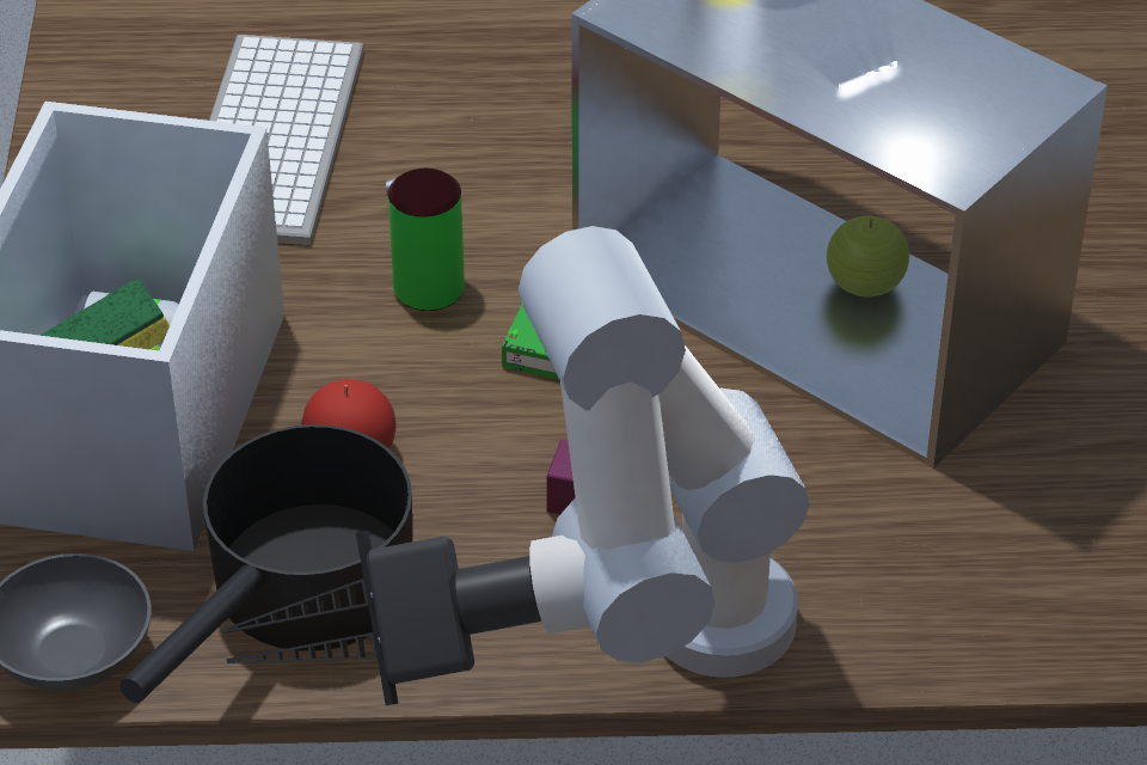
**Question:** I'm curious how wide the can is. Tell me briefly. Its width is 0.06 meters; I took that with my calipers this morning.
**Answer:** The width across the can works out to 0.06 meters.

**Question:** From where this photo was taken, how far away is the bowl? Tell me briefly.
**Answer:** Relative to the camera, the bowl sits at a depth of 2.21 meters.

